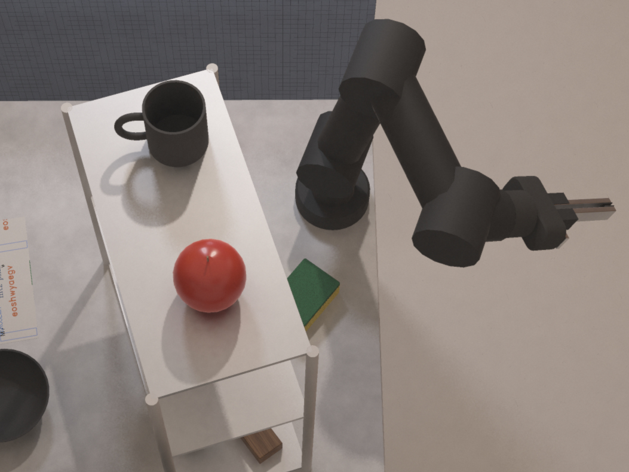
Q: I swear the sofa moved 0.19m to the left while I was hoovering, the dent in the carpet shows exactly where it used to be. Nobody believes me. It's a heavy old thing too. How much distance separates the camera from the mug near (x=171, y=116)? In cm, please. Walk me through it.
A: Physical size ≈ 9.4 cm
Edge pixels: (143, 101), (208, 144)
Size in the image = sqrt((208 - 143)^2 + (144 - 101)^2) = 78 px
Focal length ≈ 1350 px
Depth = focal length * physical size / size in the image = 1350 * 9.4 / 78 = 162.7 cm
